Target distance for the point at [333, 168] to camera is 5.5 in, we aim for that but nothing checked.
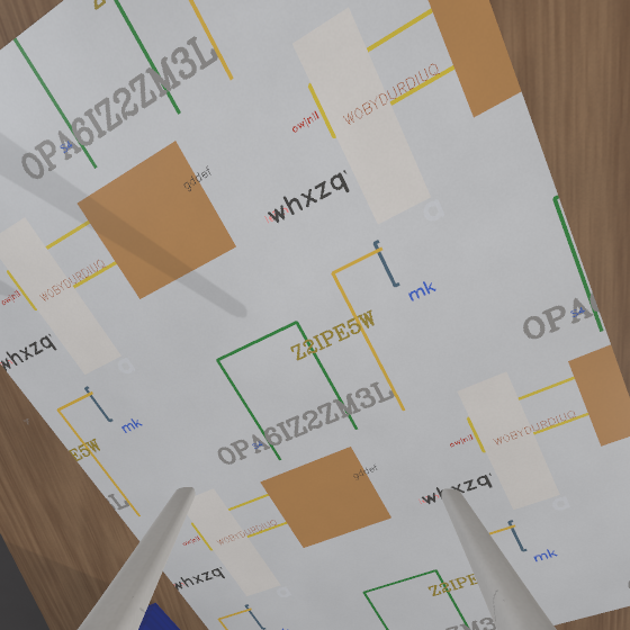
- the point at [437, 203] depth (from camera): 5.2 in
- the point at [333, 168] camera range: 5.2 in
